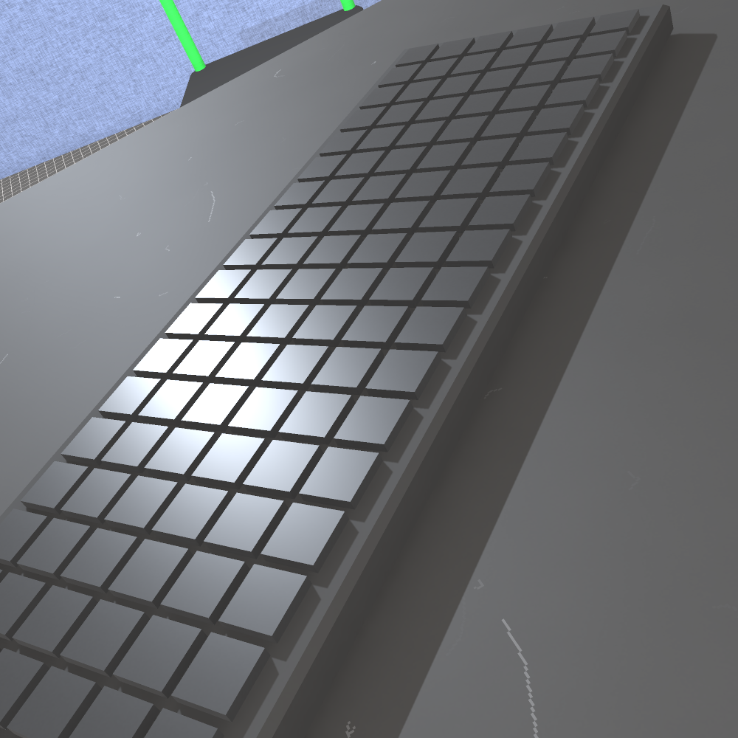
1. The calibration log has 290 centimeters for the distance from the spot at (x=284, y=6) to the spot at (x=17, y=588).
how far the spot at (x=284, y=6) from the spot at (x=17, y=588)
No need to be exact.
The straight-line distance between the spot at (x=284, y=6) and the spot at (x=17, y=588) is 290 centimeters.
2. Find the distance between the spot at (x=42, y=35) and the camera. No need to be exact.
The camera sees the spot at (x=42, y=35) at a depth of 288 centimeters.
